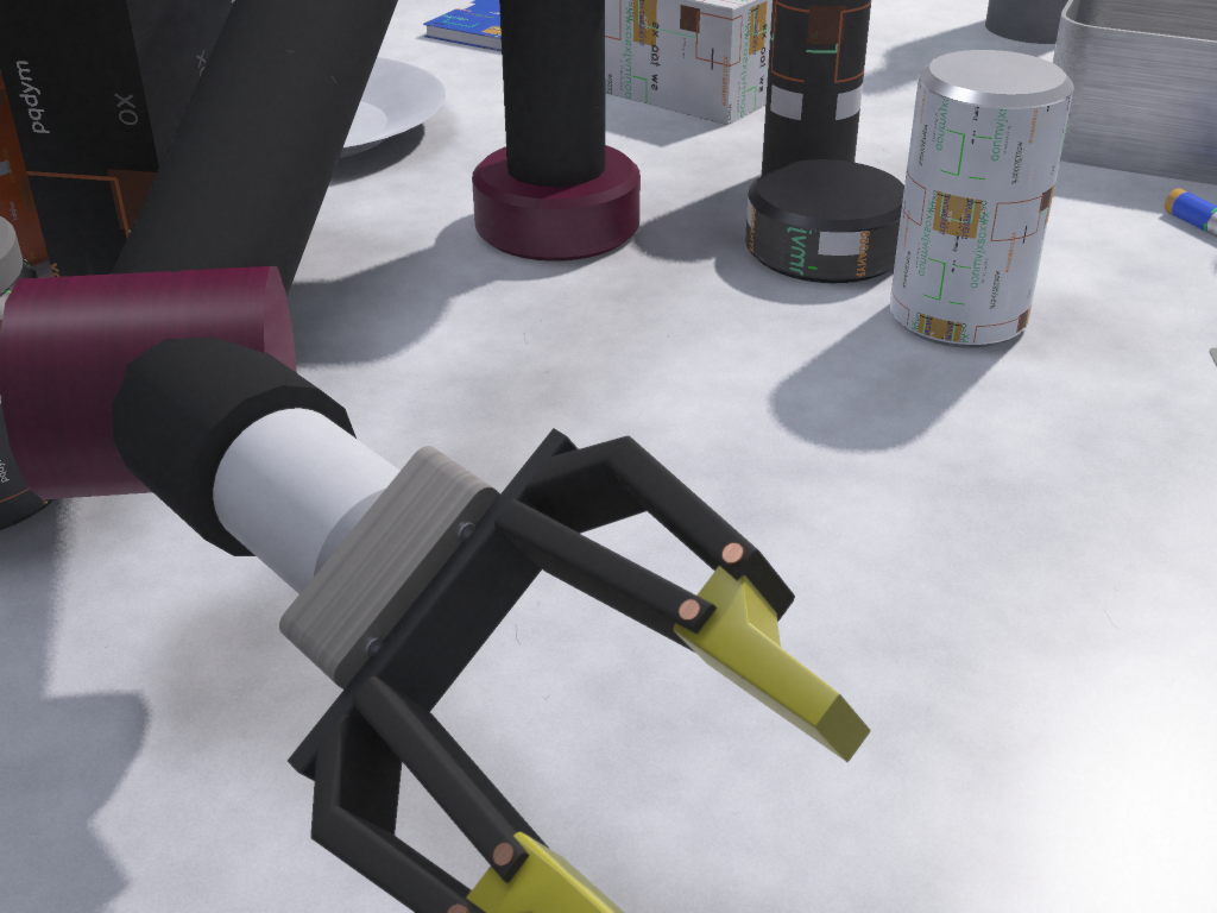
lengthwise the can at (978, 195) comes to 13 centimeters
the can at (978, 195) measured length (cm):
13
